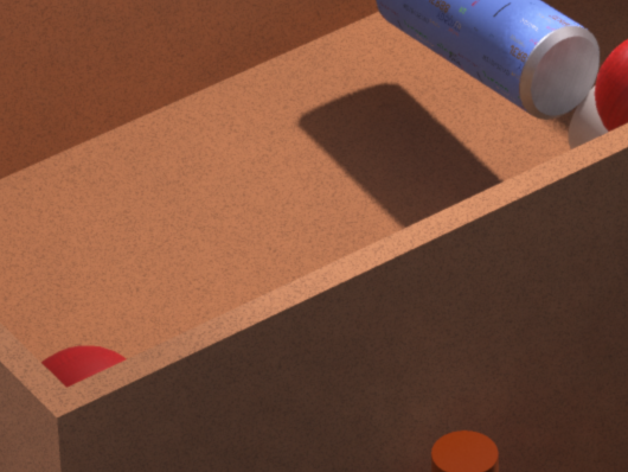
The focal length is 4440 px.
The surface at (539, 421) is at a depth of 2.12 m.
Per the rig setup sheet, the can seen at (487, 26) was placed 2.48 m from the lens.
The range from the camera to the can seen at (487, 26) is 2.48 m.
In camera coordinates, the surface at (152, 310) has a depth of 2.46 m.
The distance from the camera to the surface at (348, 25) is 2.65 m.
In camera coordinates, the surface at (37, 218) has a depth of 2.52 m.
